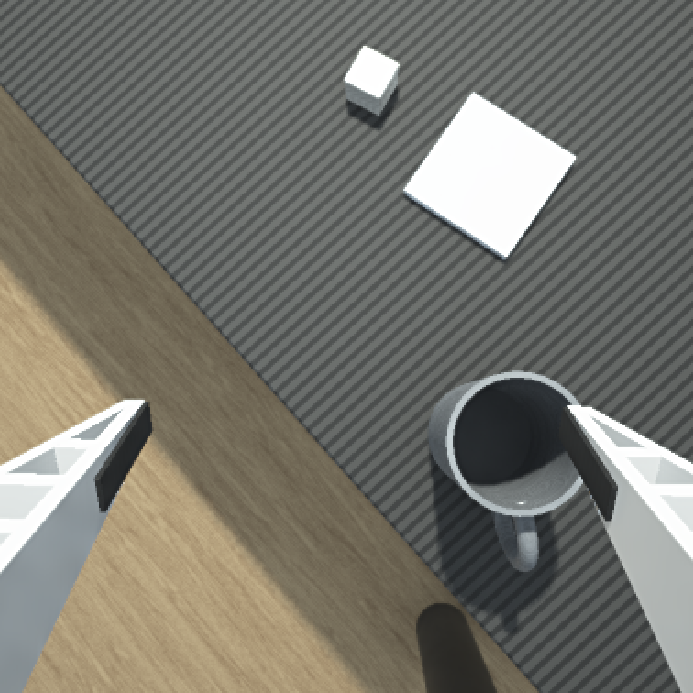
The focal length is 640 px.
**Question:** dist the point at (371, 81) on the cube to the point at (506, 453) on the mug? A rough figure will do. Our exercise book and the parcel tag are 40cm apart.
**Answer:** 26cm.

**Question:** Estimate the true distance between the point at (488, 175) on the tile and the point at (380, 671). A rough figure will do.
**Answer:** 95cm.

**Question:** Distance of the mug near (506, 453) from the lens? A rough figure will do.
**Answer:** 41cm.

